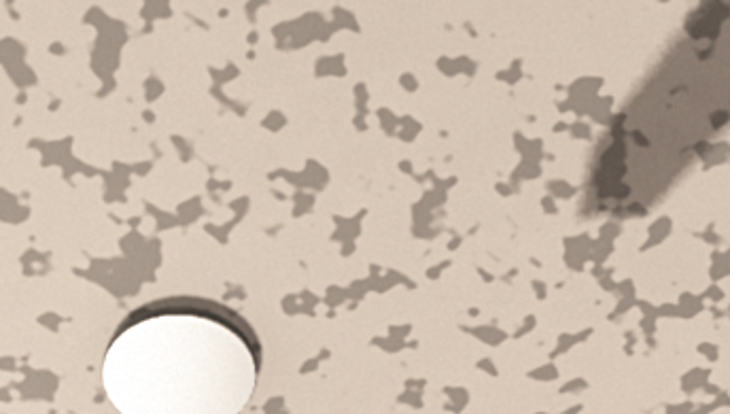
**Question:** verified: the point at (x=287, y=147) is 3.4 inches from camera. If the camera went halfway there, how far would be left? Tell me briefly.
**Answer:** It works out to 1.7 inches.

